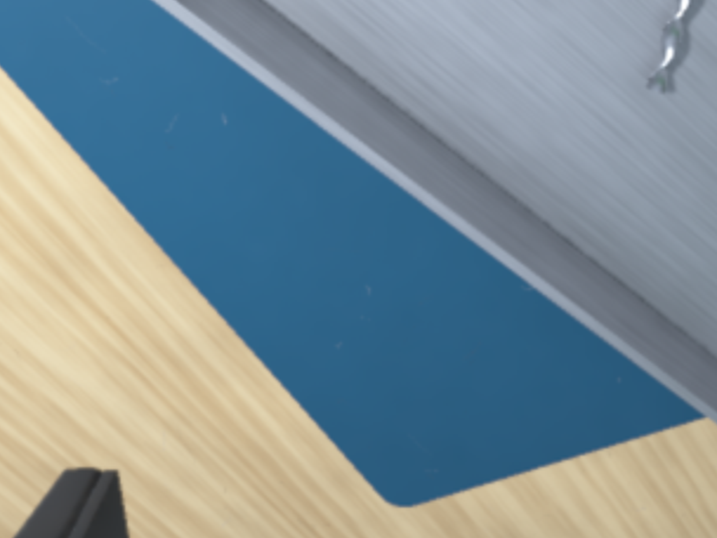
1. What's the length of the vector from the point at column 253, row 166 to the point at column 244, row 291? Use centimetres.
5.8
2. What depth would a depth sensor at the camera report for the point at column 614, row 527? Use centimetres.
42.8
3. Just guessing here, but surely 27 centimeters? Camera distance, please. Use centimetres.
42.8
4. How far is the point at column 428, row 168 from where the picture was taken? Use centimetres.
29.8
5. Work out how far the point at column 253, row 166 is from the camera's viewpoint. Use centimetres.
33.5
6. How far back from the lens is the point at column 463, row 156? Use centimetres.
31.5
